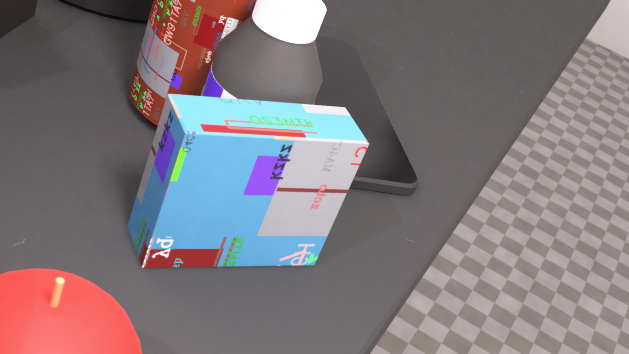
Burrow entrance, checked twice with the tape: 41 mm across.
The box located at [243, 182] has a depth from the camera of 403 mm.
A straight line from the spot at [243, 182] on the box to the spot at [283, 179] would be 18 mm long.
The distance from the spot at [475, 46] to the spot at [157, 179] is 390 mm.
